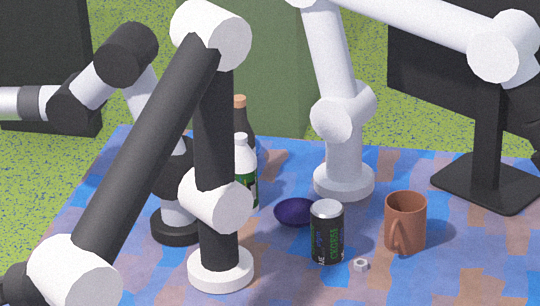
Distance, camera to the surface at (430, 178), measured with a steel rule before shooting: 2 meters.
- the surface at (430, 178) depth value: 2 meters
